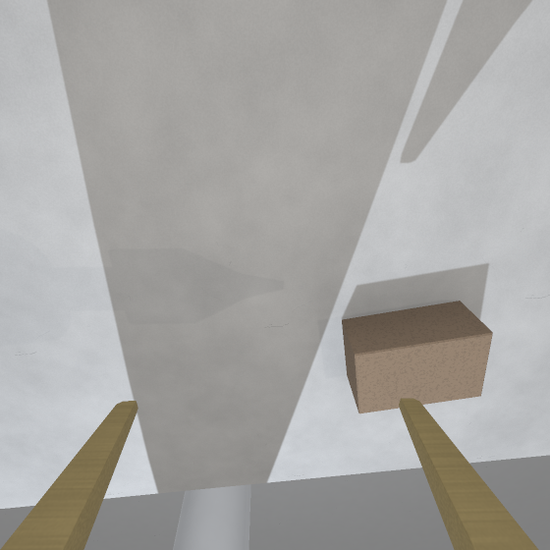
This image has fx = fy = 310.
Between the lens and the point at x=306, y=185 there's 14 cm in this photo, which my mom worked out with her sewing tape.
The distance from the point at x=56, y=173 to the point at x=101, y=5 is 6.6 cm.
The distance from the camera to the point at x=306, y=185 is 14 cm.
